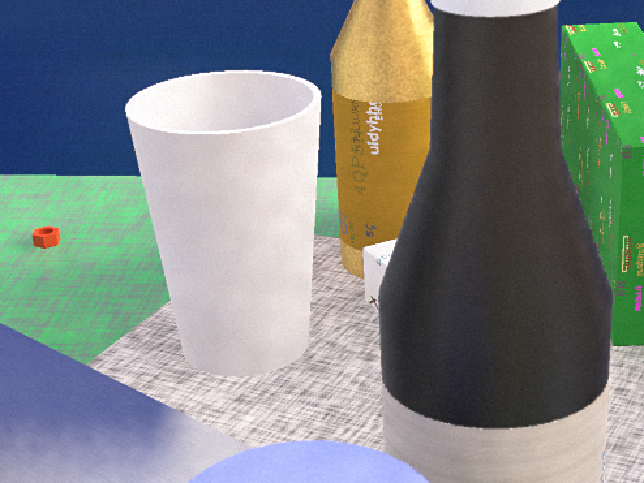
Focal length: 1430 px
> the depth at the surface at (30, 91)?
roughly 101.6cm
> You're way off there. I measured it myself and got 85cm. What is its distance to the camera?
85cm
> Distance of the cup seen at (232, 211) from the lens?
roughly 47.9cm
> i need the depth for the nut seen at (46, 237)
roughly 62.7cm
